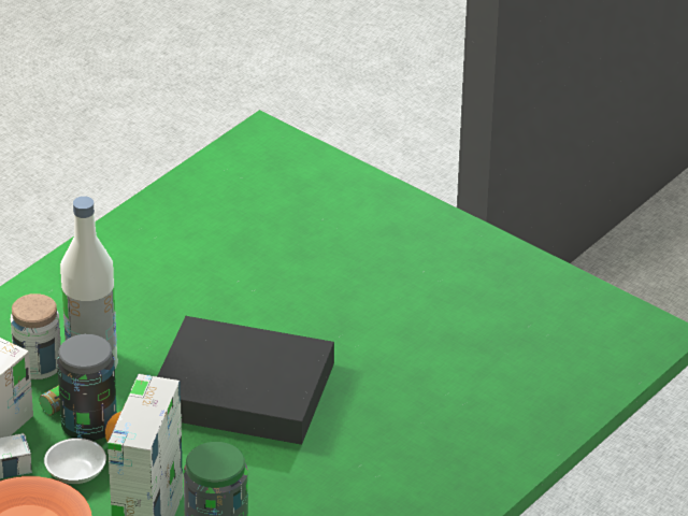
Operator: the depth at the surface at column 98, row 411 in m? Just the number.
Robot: 4.09
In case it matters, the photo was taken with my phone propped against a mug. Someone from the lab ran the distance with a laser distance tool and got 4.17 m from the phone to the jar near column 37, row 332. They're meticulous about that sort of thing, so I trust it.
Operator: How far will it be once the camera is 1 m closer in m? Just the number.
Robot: 3.17
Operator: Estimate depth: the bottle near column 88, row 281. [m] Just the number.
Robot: 4.12
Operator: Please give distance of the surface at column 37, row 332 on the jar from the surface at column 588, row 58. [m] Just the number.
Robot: 1.47
